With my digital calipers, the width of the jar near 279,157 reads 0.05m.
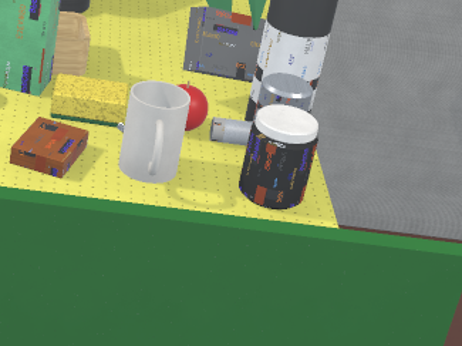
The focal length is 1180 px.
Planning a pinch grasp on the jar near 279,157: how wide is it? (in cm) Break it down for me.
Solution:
Actual size = 5.0 cm (from the question)
Answer: 5.0 cm
